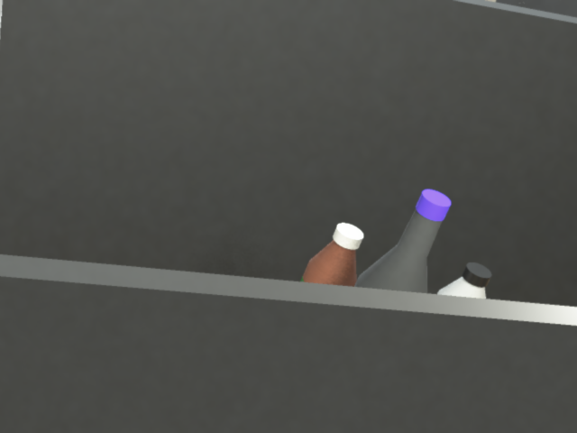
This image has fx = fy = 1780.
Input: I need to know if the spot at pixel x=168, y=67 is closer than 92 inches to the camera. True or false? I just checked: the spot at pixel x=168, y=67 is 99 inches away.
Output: false
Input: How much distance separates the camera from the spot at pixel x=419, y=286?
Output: 82 inches from the camera.
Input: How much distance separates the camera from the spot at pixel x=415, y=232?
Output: 81 inches.
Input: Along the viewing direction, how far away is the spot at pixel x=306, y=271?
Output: Depth: 89 inches.
